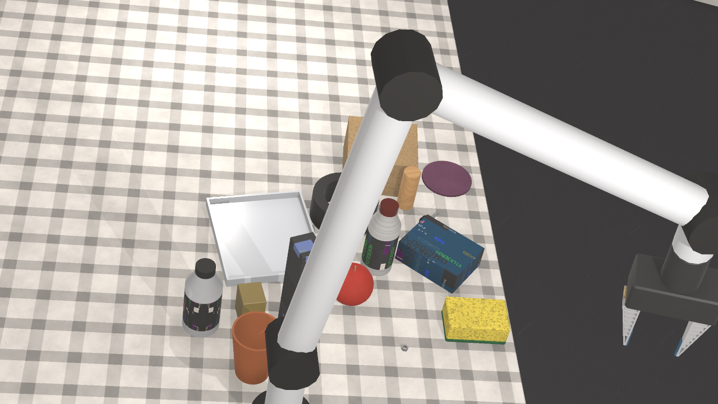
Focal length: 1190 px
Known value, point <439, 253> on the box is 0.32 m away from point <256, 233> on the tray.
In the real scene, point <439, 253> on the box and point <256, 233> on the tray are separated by 0.32 m, point to point.
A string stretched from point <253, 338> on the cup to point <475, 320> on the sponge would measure 0.37 m.
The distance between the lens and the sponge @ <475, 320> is 1.95 m.
